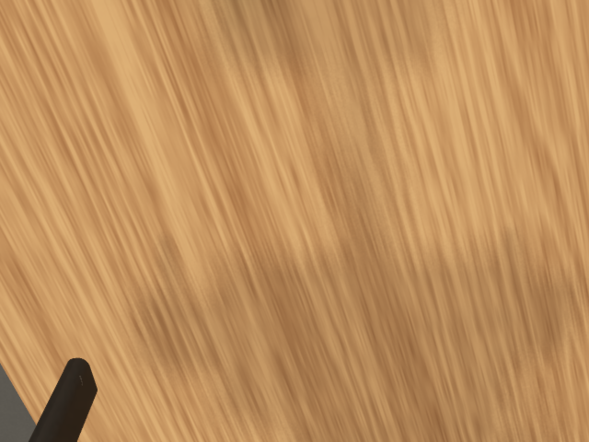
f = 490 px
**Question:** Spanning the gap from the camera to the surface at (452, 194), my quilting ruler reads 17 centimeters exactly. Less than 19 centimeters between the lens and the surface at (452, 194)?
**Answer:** Yes.

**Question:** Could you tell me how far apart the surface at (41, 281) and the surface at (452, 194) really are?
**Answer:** About 14.6 centimeters.

